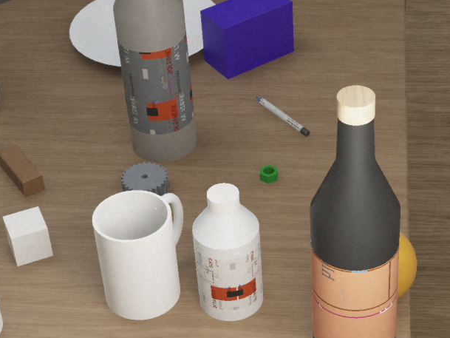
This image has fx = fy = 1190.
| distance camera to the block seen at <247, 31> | 1465mm |
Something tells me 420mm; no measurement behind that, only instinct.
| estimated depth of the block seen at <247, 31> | 1465mm |
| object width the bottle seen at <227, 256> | 62mm |
